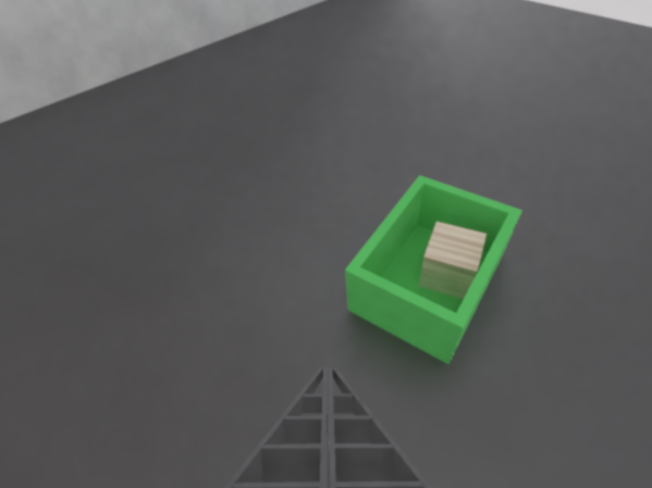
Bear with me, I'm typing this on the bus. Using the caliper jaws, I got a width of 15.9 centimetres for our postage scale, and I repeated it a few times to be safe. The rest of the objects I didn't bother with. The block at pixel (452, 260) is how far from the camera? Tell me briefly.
Maybe 27 centimetres.
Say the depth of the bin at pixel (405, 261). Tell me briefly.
Close to 31.9 centimetres.
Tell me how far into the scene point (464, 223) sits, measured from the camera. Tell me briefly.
Approximately 31.1 centimetres.
